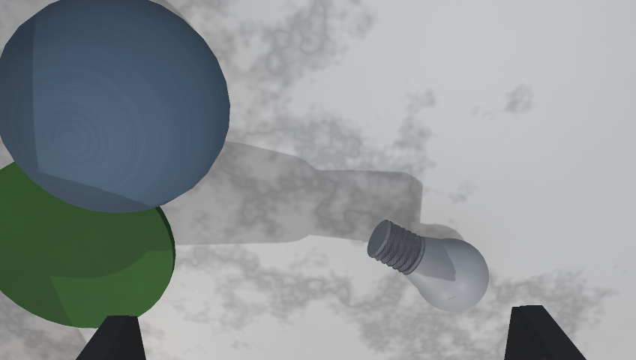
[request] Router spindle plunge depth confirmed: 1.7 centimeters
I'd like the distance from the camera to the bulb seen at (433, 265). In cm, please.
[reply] About 18 centimeters from the camera.
